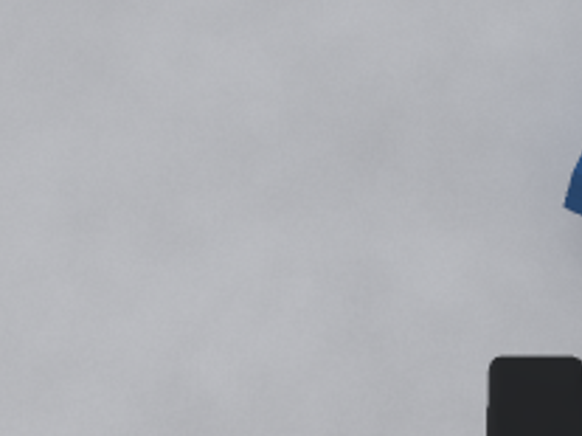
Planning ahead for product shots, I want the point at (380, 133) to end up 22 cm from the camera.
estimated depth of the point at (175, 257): 29.1 cm.
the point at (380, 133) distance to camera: 29.9 cm.
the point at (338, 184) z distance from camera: 29.5 cm.
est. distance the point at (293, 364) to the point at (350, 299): 1.8 cm.
